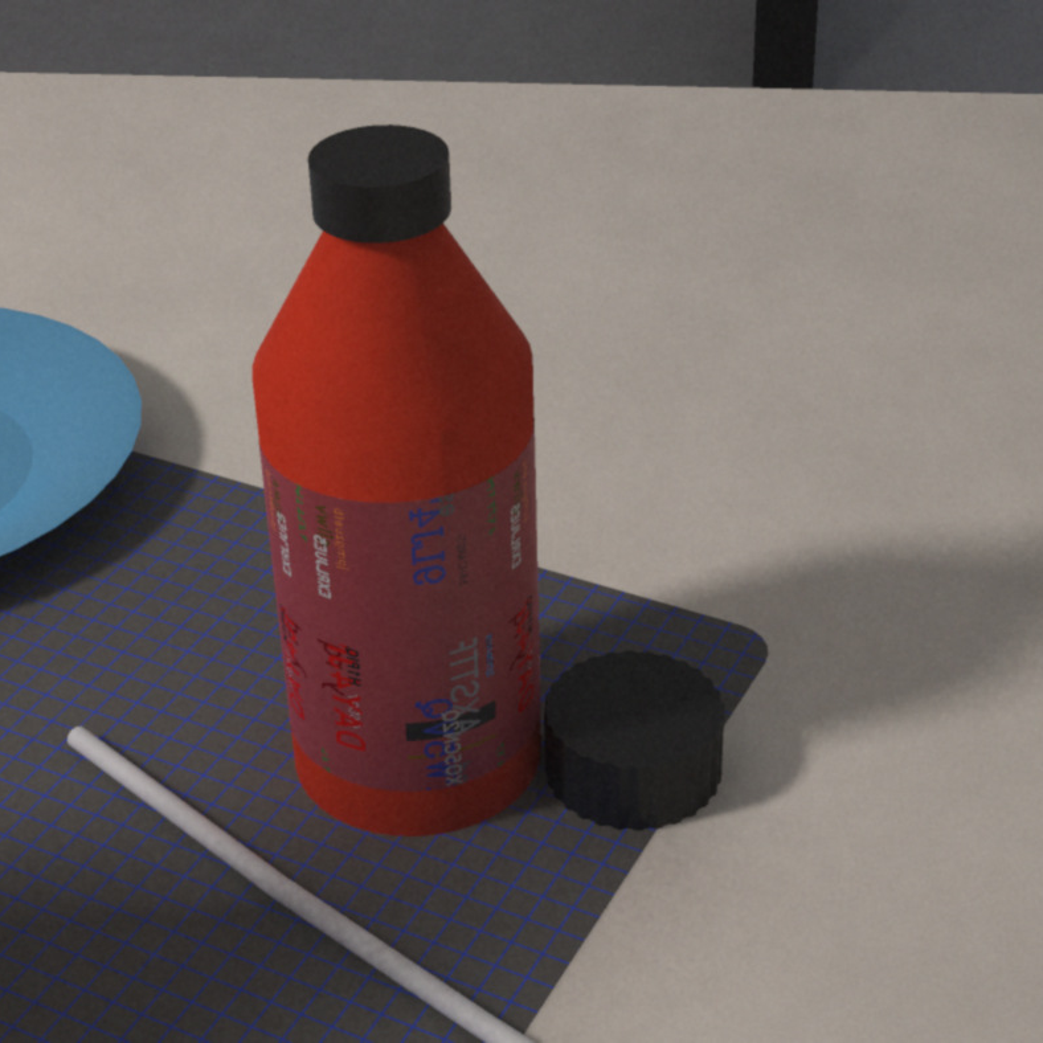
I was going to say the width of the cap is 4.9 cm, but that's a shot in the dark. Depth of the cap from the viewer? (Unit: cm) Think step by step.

Actual span ≈ 4.3 cm
Edge pixels: (544, 741), (722, 741)
Span in pixels = 722 - 544 = 178 px
Focal length ≈ 2110 px
Depth = focal length × actual span / span in pixels = 2110 × 4.3 / 178 = 51.0 cm
